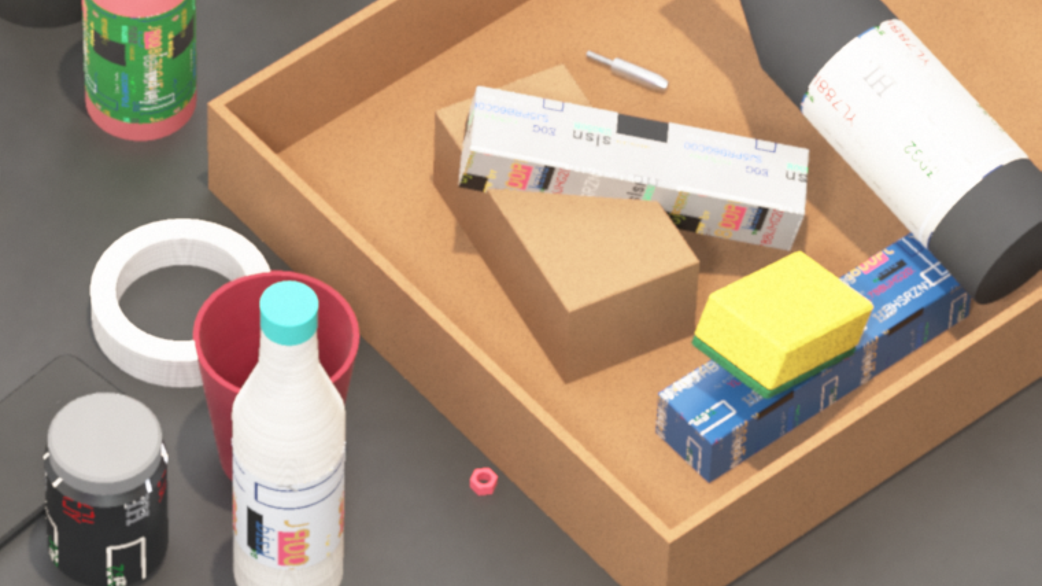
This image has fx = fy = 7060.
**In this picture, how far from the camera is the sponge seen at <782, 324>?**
Approximately 386 cm.

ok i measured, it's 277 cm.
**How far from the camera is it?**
277 cm.

